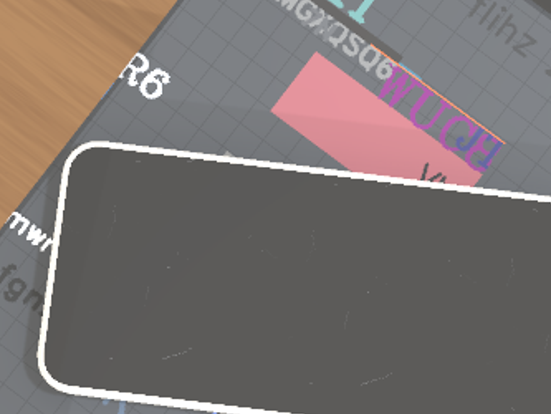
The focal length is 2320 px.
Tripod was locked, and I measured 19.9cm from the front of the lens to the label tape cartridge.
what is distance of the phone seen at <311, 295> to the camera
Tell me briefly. The phone seen at <311, 295> is at a depth of 69.1cm.
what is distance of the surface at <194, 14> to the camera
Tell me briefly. The distance from the camera to the surface at <194, 14> is 71.2cm.
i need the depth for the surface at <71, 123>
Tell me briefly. The surface at <71, 123> is at a depth of 145.2cm.
